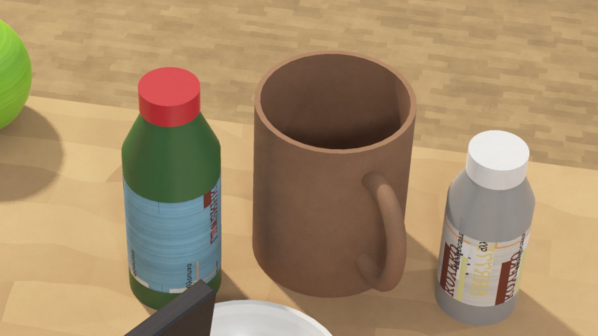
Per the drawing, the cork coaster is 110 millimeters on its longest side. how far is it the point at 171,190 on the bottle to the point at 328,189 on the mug 79 millimeters.
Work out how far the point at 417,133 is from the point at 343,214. 1420 millimeters.
